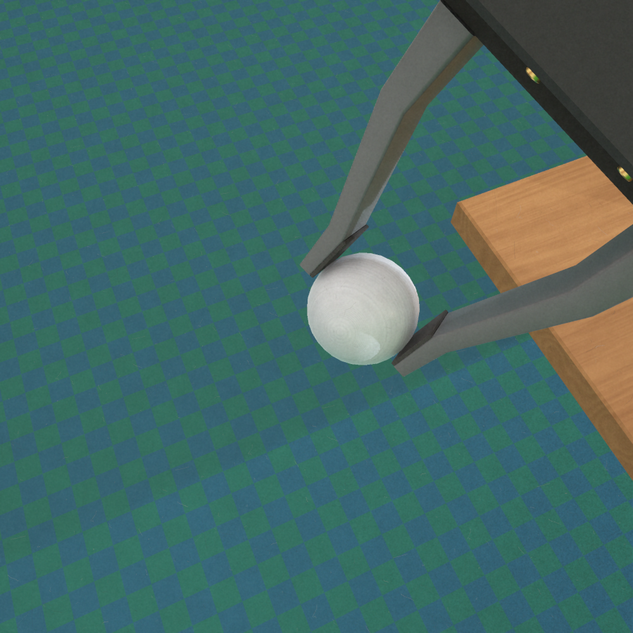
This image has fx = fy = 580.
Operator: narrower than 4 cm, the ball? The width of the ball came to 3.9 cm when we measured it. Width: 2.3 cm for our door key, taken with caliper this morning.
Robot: Yes.
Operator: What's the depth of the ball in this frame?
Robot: 19.2 cm.
